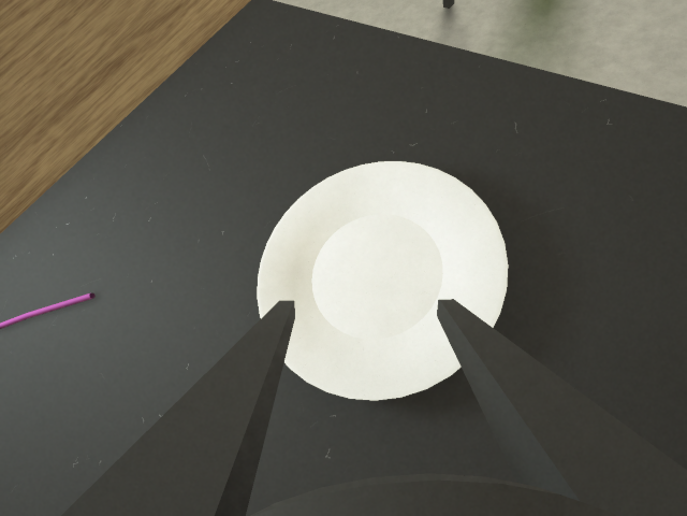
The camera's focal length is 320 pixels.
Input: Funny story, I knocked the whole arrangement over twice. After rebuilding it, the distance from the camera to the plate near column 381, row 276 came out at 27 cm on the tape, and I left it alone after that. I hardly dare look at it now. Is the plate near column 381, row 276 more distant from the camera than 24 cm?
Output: yep
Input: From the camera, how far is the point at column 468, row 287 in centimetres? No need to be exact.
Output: 23 cm
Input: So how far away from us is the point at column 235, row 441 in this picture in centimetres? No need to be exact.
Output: 9 cm
